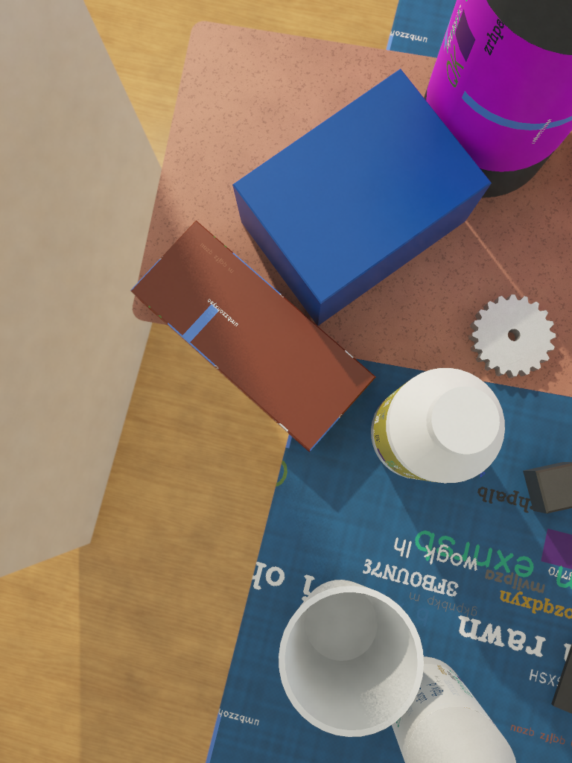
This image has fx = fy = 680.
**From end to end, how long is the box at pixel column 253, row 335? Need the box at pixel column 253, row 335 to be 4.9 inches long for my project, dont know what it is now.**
5.7 inches

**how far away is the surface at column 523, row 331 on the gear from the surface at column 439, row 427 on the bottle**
6 inches

